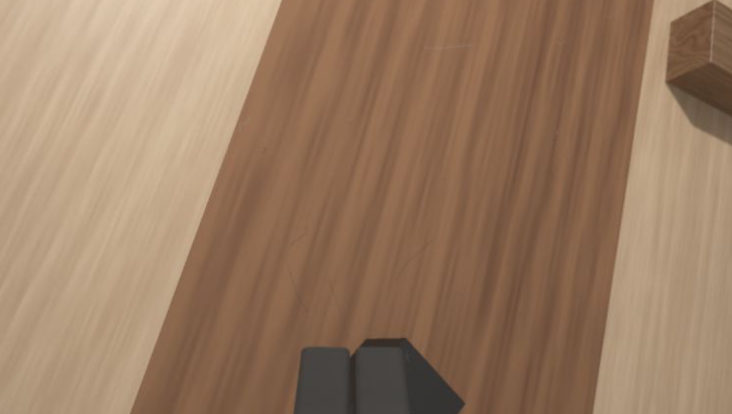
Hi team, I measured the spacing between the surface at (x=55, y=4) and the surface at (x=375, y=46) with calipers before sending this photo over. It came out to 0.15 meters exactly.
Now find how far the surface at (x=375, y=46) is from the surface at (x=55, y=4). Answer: 0.15 meters
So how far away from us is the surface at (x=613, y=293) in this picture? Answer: 0.372 meters
